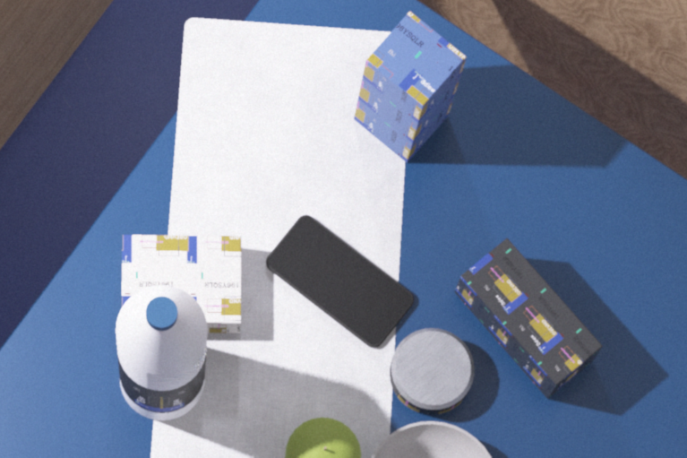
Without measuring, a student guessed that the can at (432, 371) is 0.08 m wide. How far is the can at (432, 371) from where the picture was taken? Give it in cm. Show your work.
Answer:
Real size ≈ 8.5 cm
Edges: (394, 352), (469, 389)
Size in pixels = √((469 − 394)² + (389 − 352)²) = 84 px
Focal length ≈ 3020 px
Distance = focal length × real size ÷ size in pixels = 3020 × 8.5 ÷ 84 = 305.6 cm
